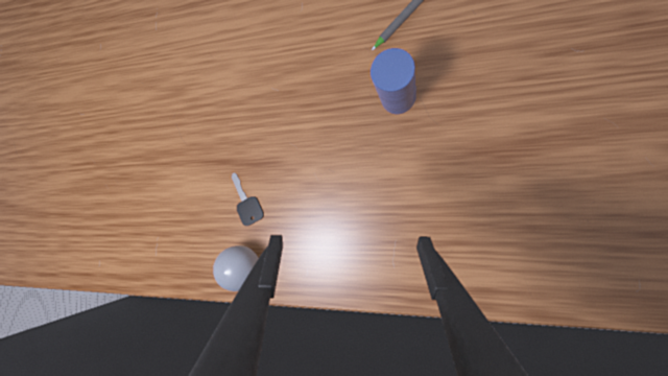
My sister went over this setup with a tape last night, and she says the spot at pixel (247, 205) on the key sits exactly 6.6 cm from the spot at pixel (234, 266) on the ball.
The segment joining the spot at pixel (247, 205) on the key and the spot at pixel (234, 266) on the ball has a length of 6.6 cm.
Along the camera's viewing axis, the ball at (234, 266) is 28 cm out.
